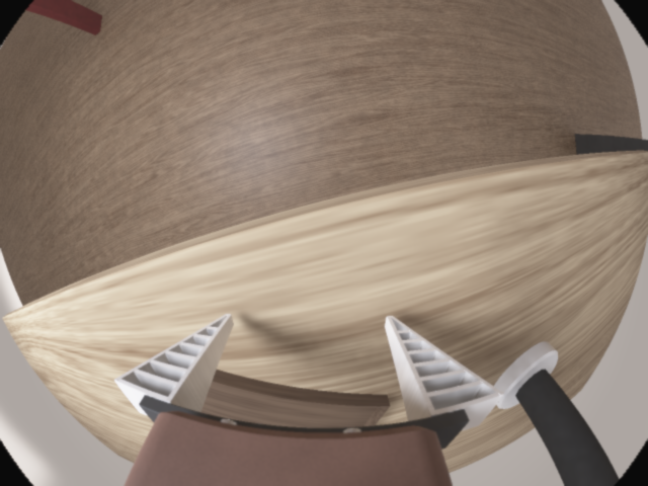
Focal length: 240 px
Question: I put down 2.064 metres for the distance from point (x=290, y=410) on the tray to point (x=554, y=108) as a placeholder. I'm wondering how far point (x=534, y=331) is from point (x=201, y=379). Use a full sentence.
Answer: Going straight from point (x=201, y=379) to point (x=534, y=331) covers 0.261 metres.

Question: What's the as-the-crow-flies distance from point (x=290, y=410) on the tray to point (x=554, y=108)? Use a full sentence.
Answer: The vector from point (x=290, y=410) on the tray to point (x=554, y=108) has a length of 1.862 metres.

